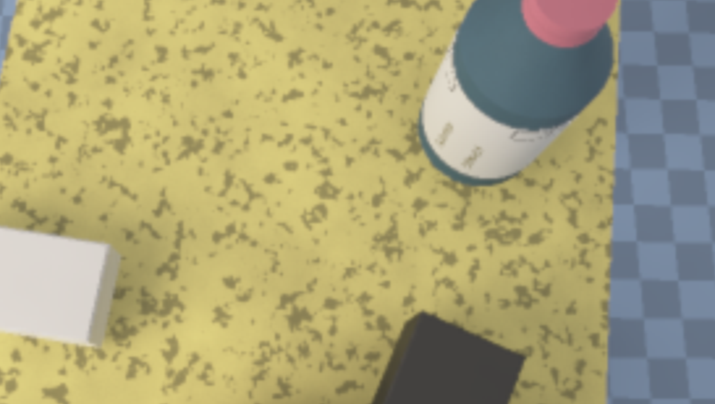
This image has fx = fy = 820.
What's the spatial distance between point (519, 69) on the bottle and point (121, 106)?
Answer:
20.6cm
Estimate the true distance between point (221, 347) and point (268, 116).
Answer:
11.9cm
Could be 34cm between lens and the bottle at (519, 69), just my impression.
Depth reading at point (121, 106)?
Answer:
41.3cm
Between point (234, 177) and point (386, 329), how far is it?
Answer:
10.7cm
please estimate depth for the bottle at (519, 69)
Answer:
31.6cm
